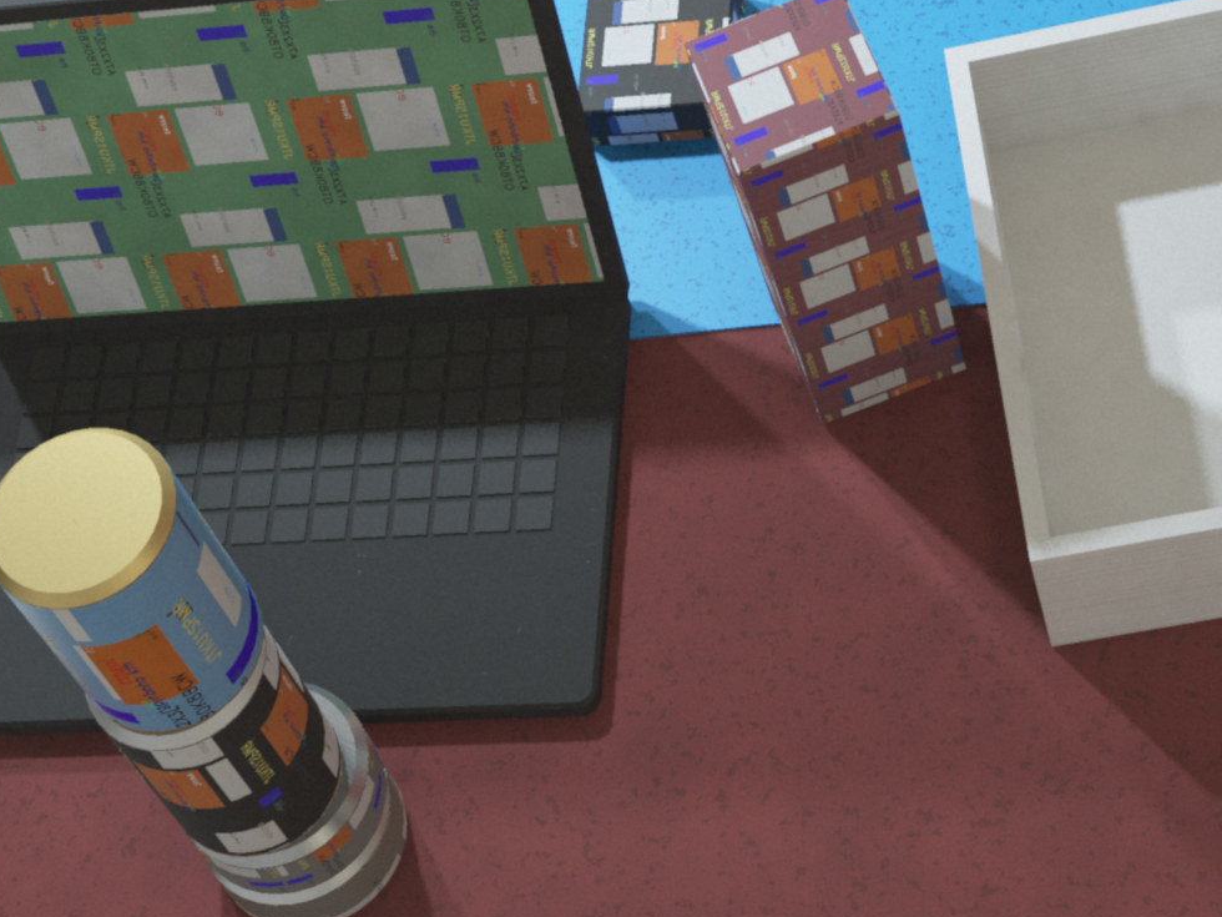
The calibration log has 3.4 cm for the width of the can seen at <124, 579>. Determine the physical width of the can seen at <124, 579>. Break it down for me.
Real span ≈ 3.4 cm (as stated)
There's nothing to calculate: the width is 3.4 cm.
